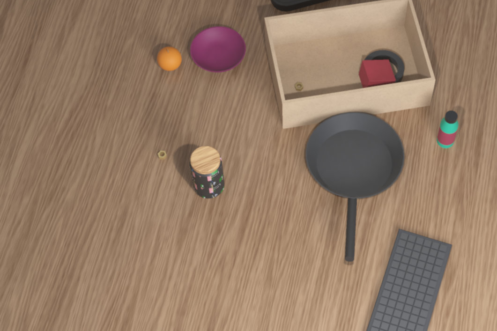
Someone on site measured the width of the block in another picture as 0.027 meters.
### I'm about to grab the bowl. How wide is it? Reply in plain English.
Something like 0.14 meters.

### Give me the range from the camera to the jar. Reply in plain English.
That's 2.47 meters.

